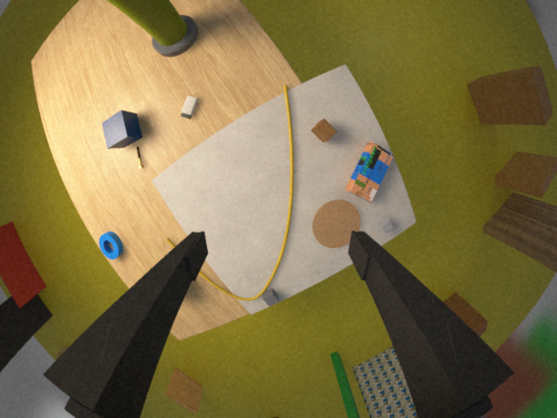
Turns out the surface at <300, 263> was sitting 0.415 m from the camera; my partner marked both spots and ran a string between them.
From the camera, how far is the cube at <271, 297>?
~0.407 m.

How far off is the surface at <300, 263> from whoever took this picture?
0.415 m.

